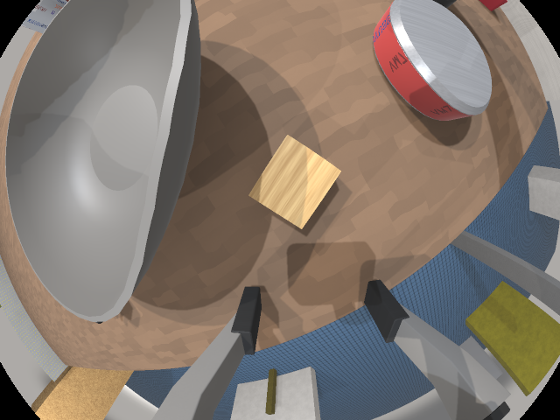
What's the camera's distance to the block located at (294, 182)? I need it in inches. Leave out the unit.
3.4
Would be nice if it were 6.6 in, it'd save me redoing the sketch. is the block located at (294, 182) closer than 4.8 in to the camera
yes
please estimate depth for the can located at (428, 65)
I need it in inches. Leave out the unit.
2.3
